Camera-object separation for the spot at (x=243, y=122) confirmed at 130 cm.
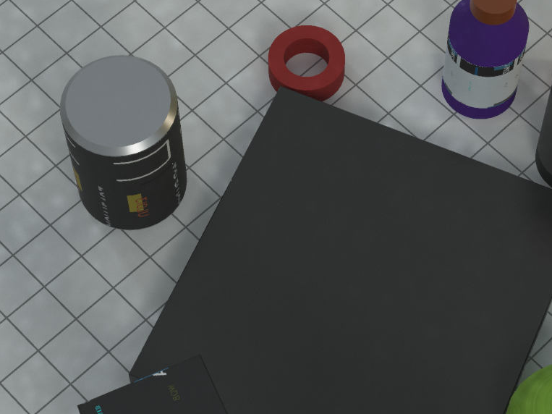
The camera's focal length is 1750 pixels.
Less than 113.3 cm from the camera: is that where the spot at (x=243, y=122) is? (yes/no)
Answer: No
